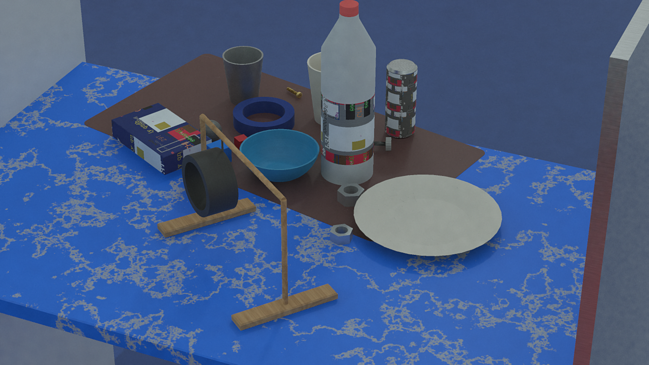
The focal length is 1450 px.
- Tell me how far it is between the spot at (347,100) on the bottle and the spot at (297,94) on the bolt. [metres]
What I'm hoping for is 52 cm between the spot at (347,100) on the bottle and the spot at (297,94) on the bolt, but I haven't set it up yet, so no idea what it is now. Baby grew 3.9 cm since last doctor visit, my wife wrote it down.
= 0.35
